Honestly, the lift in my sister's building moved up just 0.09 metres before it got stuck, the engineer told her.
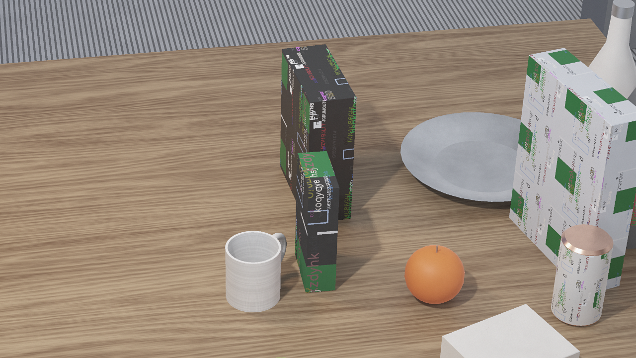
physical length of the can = 0.13 metres.
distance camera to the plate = 2.21 metres.
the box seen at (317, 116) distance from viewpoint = 1.96 metres.
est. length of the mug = 0.11 metres.
